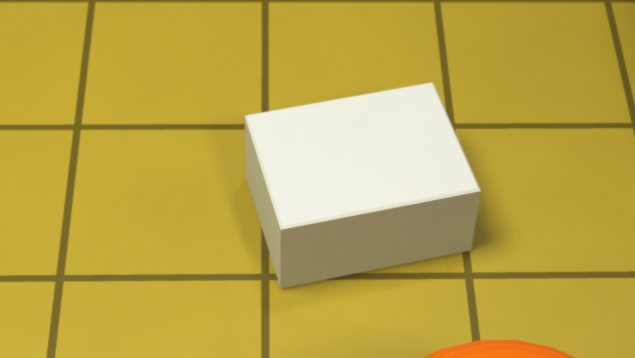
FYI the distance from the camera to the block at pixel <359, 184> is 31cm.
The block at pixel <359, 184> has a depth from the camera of 31cm.
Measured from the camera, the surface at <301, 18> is 37.6cm away.
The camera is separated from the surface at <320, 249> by 31.1cm.
